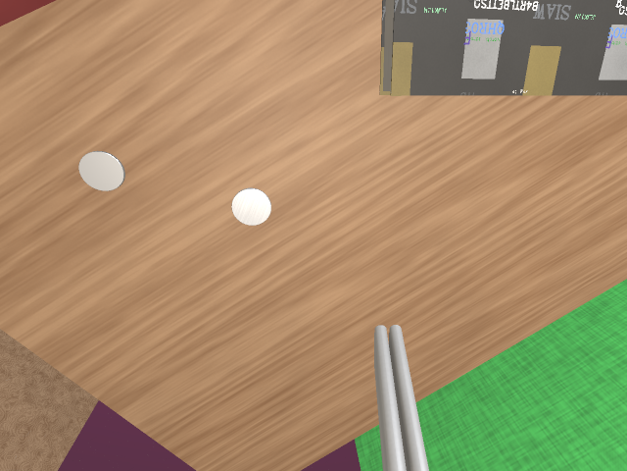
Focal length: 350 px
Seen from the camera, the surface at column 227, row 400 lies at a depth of 259 mm.
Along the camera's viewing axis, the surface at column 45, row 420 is 579 mm out.
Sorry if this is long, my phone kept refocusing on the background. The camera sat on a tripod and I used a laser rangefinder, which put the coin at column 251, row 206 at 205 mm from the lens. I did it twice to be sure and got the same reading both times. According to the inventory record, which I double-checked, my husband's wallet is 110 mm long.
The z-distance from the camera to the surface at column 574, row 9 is 159 mm.
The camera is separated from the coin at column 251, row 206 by 205 mm.
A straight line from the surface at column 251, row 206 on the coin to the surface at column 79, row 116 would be 90 mm long.
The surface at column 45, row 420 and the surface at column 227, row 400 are 491 mm apart.
